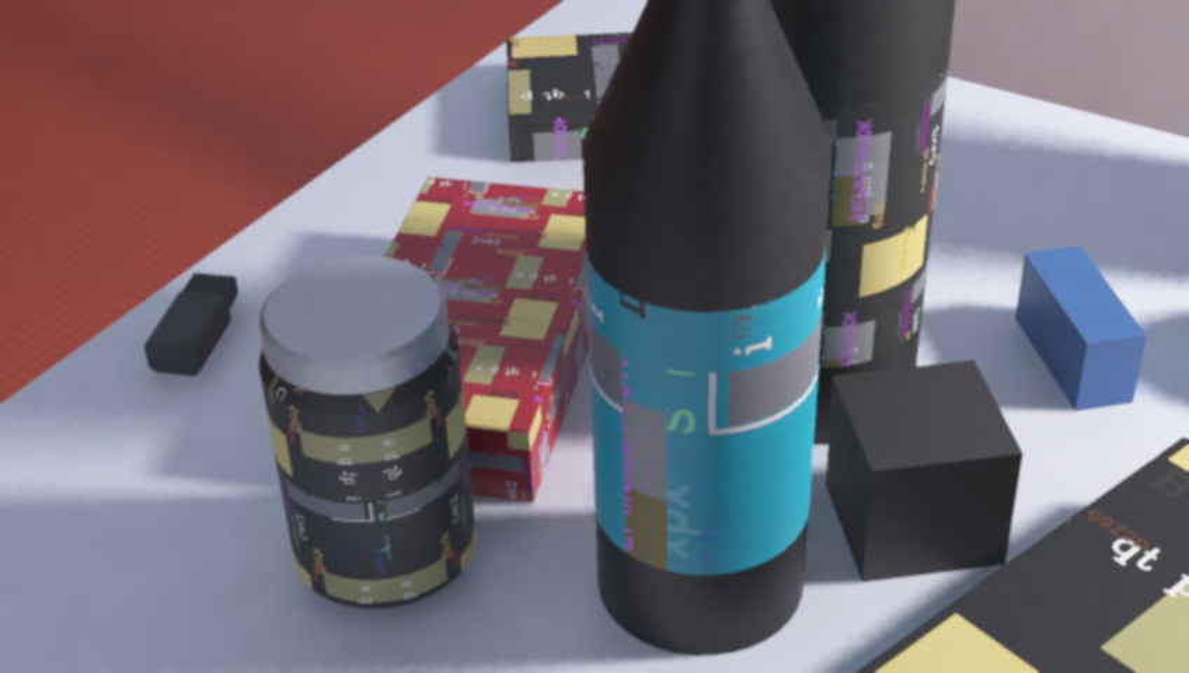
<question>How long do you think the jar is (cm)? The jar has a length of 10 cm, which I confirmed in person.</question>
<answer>10 cm</answer>
